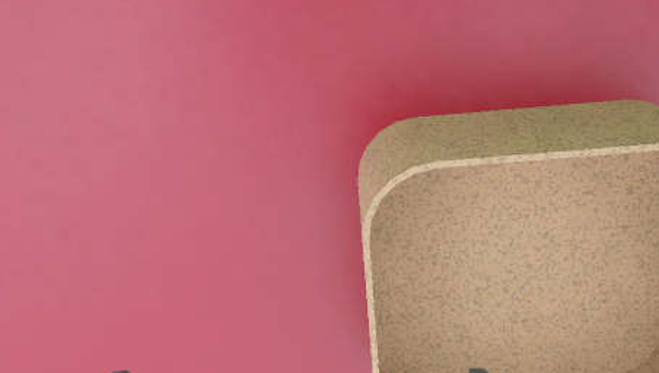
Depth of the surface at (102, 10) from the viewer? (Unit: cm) 25.2 centimeters
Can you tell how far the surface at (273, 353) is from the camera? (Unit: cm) 30.6 centimeters
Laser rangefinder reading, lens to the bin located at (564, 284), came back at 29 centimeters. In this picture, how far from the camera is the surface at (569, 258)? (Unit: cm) 28.5 centimeters
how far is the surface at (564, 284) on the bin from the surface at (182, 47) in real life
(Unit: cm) 20.8 centimeters
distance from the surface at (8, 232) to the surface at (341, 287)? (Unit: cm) 16.2 centimeters
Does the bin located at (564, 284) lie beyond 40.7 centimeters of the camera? no
